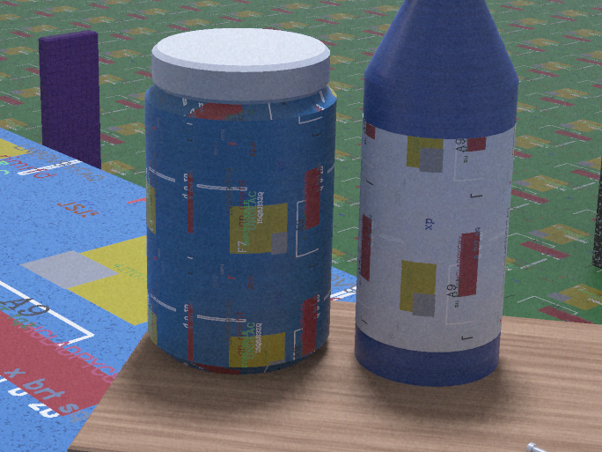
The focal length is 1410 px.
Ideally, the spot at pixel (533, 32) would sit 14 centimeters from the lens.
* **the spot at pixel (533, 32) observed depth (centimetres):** 495.6
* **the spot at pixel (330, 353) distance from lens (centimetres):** 58.8
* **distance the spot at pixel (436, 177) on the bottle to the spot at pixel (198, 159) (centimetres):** 9
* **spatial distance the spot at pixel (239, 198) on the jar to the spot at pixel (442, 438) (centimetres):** 11.6
